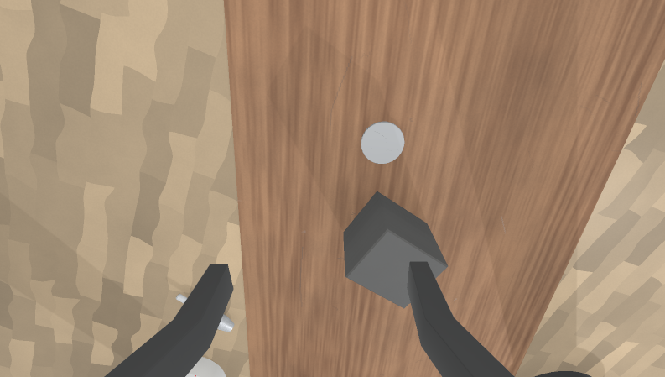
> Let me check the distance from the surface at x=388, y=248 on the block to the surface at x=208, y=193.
~11 centimeters.
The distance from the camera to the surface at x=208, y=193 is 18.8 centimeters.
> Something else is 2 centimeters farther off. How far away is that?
20.8 centimeters.
